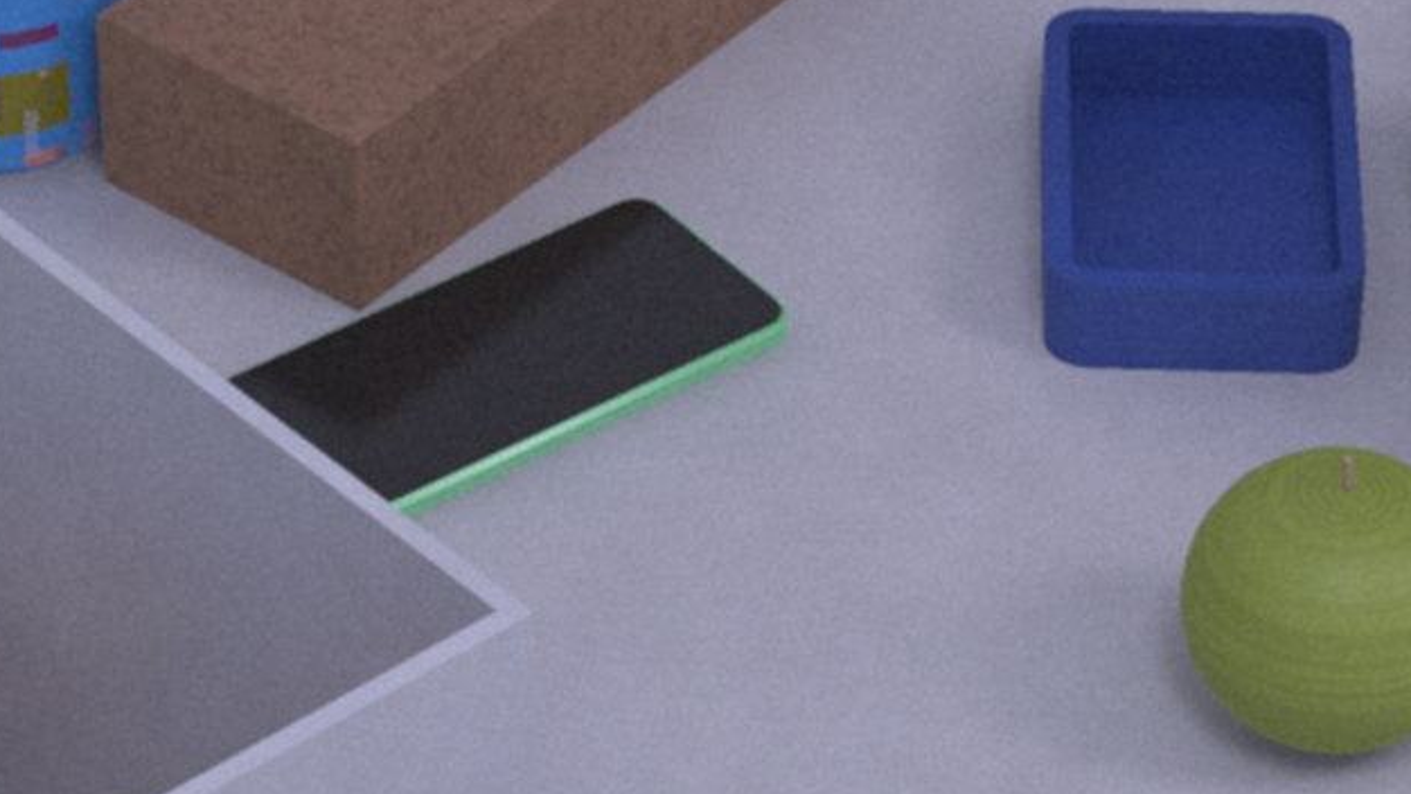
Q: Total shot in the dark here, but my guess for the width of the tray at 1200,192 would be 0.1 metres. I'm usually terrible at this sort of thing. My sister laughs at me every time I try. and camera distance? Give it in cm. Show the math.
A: True size ≈ 9.1 cm
Edge pixels: (1042, 187), (1360, 194)
Size in the image = √((1360 − 1042)² + (194 − 187)²) = 318 px
Focal length ≈ 7970 px
Distance = focal length × true size / size in the image = 7970 × 9.1 / 318 = 228.1 cm
